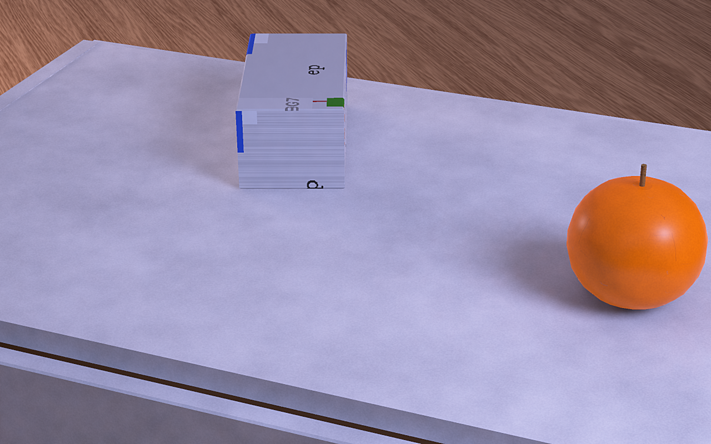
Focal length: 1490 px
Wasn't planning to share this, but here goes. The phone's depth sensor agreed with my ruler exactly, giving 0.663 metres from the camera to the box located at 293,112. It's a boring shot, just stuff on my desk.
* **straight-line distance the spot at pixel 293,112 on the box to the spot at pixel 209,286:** 0.1 metres
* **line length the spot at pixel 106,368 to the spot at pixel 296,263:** 0.161 metres
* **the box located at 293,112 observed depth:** 0.663 metres
